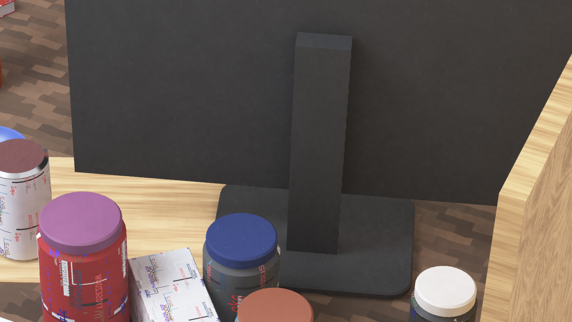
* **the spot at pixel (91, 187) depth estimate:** 1.88 m
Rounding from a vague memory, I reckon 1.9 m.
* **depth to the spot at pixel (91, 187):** 1.88 m
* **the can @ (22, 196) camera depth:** 1.72 m
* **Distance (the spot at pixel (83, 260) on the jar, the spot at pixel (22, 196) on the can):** 0.16 m
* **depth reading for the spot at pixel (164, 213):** 1.85 m
